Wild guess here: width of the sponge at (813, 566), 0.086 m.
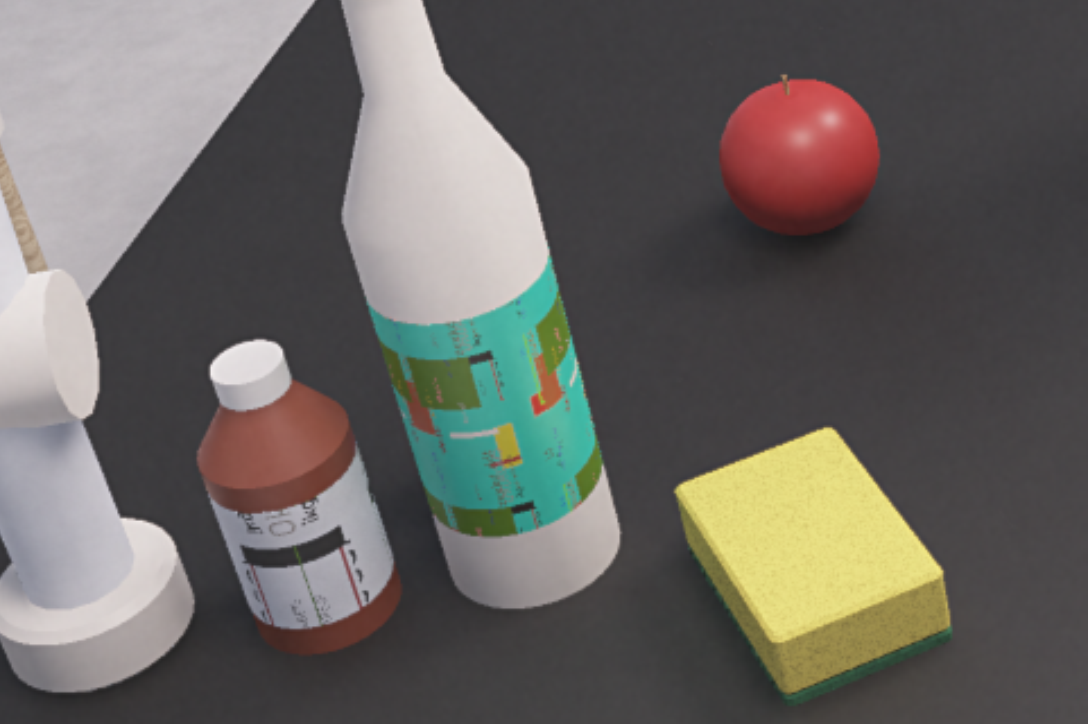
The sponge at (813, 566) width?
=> About 0.08 m
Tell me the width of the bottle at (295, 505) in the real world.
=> About 0.062 m
